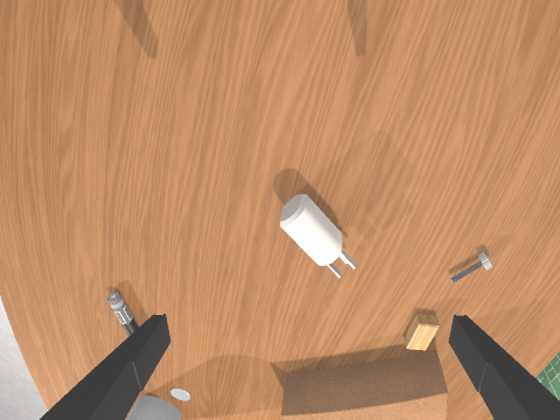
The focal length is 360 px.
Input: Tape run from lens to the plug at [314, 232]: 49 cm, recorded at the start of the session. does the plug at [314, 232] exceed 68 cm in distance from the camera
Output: No
